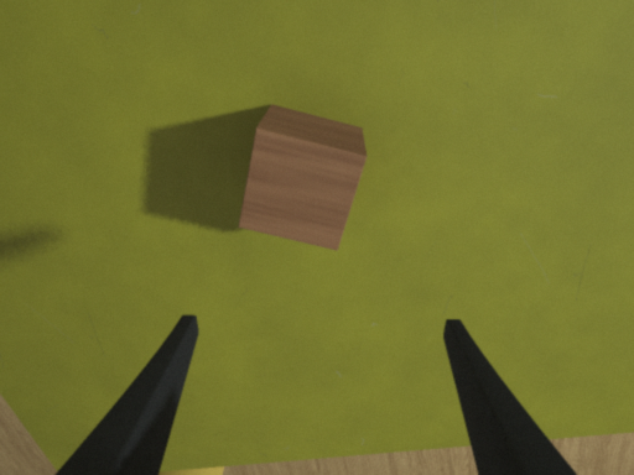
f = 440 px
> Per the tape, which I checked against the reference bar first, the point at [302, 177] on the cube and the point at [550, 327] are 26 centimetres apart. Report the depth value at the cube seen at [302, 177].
25.3 centimetres
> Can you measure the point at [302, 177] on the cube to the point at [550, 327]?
26 centimetres
